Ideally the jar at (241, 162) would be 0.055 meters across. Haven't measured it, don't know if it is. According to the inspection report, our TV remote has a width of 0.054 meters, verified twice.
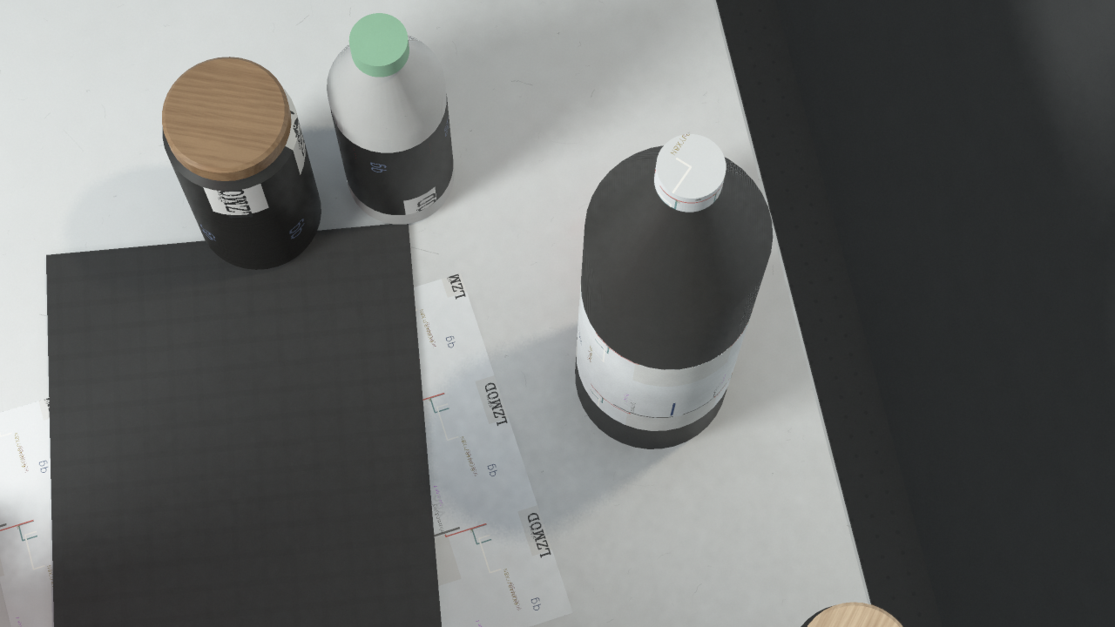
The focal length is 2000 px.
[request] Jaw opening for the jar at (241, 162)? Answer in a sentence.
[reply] I'd put it at 0.069 meters.
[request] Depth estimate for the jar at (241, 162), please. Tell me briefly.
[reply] Depth: 1.033 meters.
